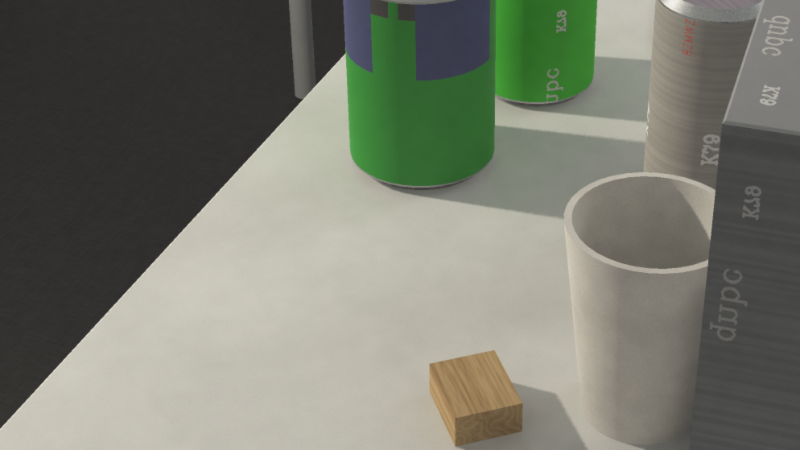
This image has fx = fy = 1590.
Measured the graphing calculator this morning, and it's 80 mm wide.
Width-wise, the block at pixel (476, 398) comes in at 32 mm.
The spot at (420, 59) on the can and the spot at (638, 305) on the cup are 208 mm apart.
